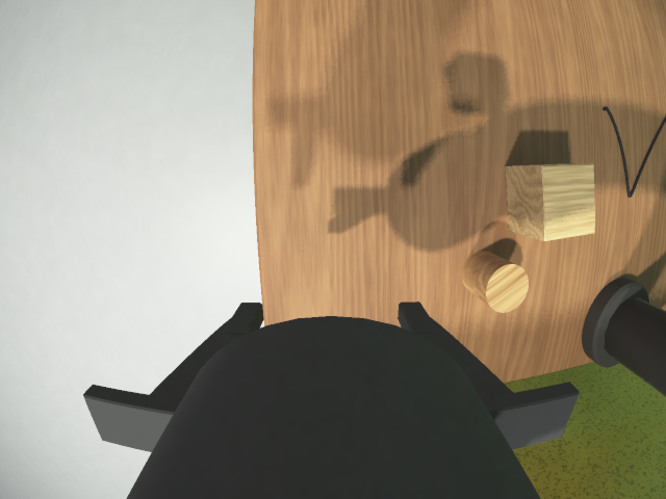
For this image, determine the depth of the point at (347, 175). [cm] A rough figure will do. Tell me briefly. I'd estimate 23 cm.
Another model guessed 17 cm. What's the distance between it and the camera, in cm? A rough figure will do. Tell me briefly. Around 23 cm.
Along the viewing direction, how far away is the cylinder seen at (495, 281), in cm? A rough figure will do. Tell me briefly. It's roughly 20 cm from the lens.
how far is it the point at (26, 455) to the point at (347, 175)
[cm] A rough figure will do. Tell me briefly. 233 cm or so.
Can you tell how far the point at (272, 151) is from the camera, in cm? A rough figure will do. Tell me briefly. Somewhere near 22 cm.
